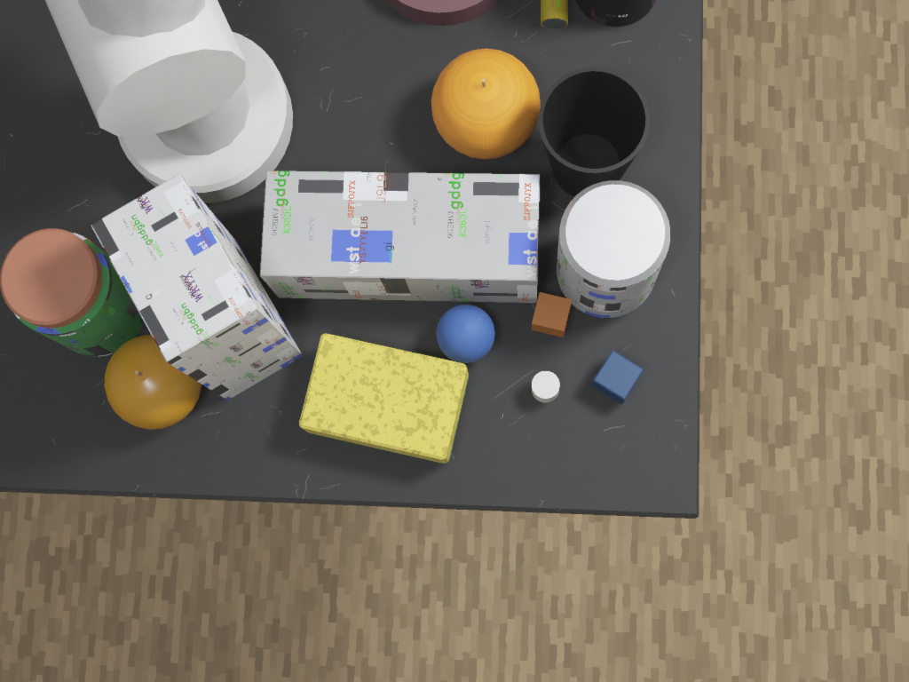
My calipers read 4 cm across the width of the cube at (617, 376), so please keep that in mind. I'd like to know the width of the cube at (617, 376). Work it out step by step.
Physical size = 4.0 cm (as stated)
So the width is 4.0 cm.
